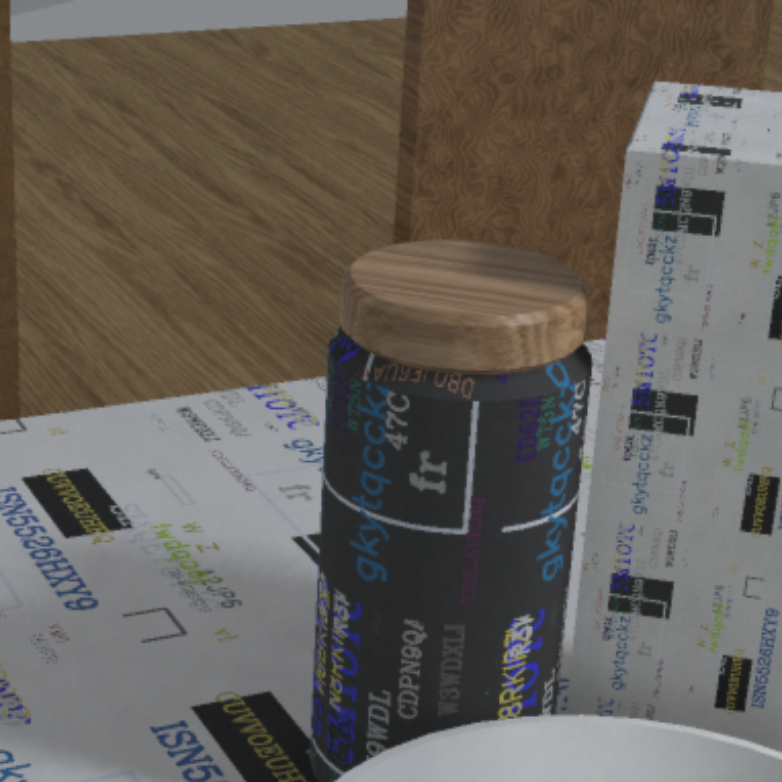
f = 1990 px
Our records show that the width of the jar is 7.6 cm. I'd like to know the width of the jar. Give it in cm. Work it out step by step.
Actual size ≈ 7.6 cm (as stated)
Answer: 7.6 cm
